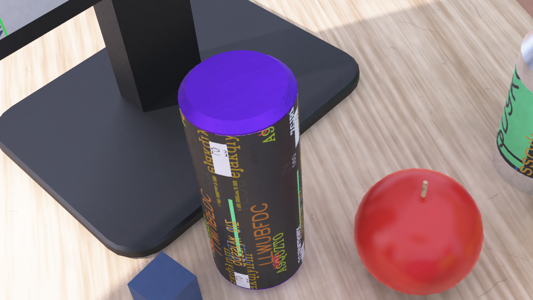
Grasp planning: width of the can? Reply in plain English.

Approximately 5.1 centimetres.

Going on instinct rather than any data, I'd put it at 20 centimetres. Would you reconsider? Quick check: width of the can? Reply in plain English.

I'd estimate 5.1 centimetres.

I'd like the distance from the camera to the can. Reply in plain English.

Approximately 30 centimetres.

